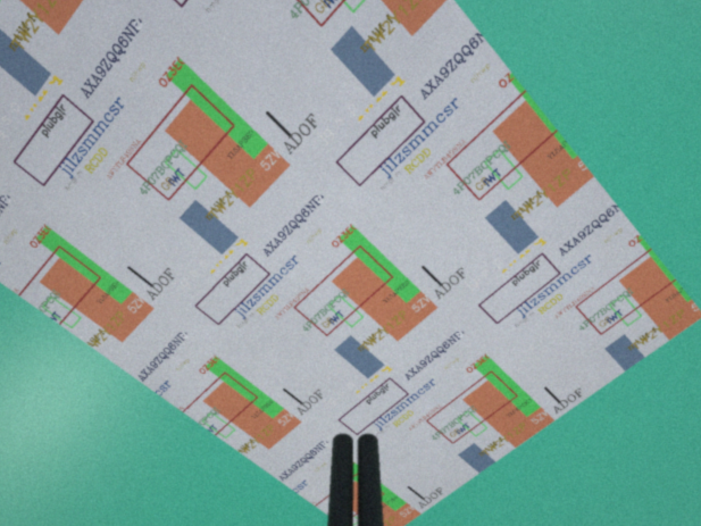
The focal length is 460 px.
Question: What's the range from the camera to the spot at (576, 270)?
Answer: Roughly 20.2 cm

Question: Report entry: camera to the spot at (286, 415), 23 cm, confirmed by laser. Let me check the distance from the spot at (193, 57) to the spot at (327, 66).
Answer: Roughly 5 cm

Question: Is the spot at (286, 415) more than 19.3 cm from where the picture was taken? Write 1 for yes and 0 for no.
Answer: 1

